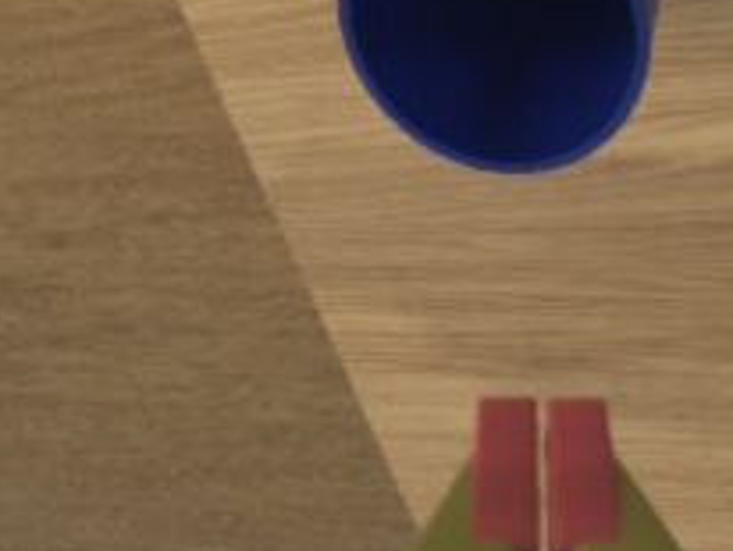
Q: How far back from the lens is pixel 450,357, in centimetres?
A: Approximately 42.8 cm
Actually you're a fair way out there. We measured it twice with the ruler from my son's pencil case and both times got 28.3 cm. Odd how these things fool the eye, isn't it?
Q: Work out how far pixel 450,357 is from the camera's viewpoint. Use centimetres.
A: 28.3 cm
